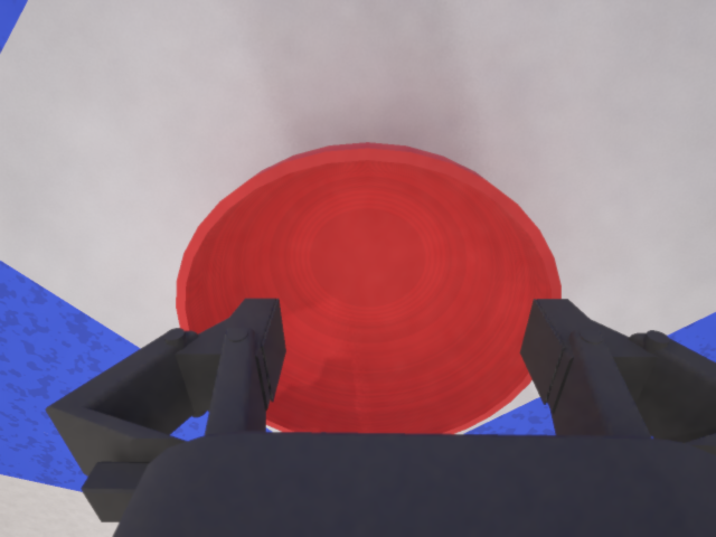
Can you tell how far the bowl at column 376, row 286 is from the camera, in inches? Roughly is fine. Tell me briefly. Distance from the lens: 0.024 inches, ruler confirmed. About 7 inches, going by the photo. Is 0.024 inches a typo?
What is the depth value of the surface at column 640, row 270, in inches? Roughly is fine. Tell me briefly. Roughly 7 inches from the viewpoint.
